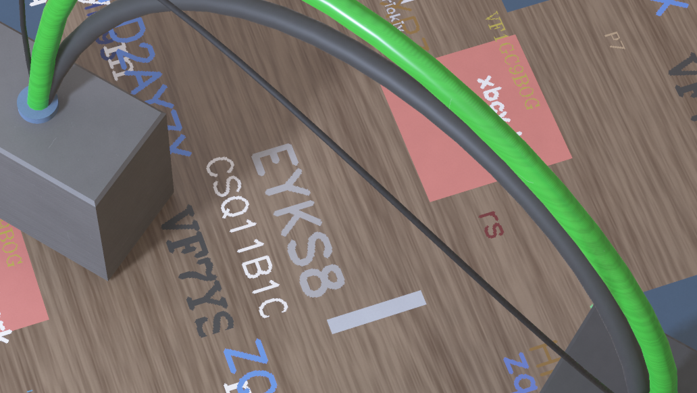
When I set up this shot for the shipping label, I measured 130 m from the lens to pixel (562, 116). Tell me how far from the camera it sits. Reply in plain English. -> Roughly 132.1 cm. The 130 m figure must have the wrong number or unit.
